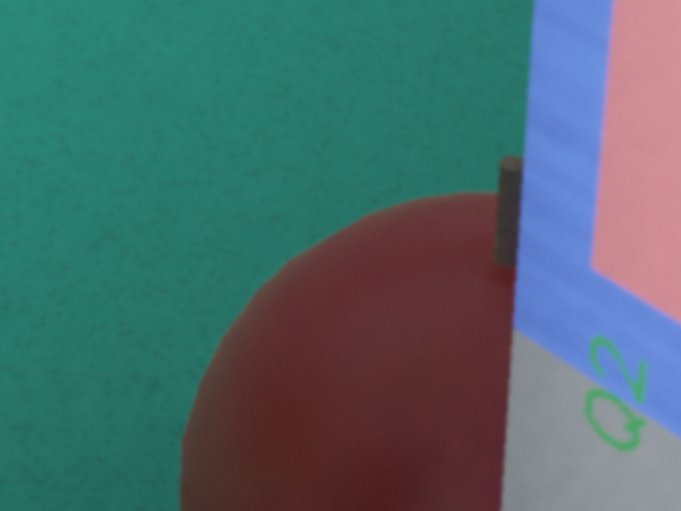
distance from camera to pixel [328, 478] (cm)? 22.8
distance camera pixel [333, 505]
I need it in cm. 22.7
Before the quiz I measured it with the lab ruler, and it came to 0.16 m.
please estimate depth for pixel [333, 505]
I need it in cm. 16
